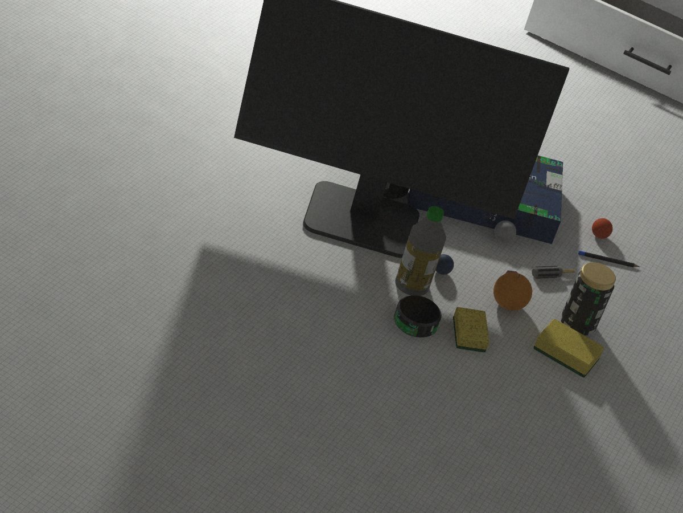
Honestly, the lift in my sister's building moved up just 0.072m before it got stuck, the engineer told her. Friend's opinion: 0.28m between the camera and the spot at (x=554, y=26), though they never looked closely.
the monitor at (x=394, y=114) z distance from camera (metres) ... 2.97
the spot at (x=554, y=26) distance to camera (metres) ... 3.81
